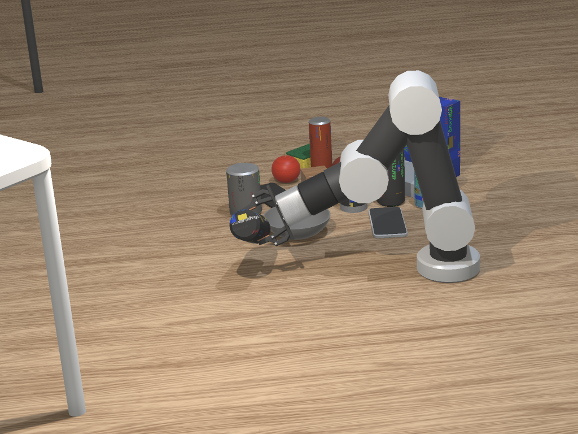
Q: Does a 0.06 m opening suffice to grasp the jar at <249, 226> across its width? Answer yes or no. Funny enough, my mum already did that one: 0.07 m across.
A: No.
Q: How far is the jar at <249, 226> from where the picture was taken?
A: The camera is 2.69 m from the jar at <249, 226>.
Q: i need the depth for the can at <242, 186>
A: 3.11 m.
